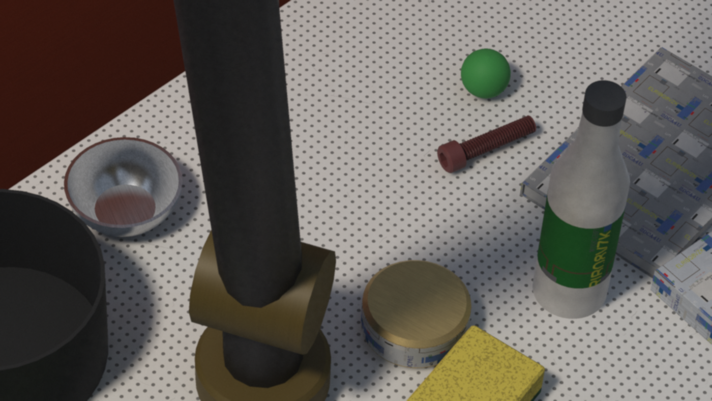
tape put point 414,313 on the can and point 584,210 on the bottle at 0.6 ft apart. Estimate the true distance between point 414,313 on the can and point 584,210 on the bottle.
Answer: 0.6 ft
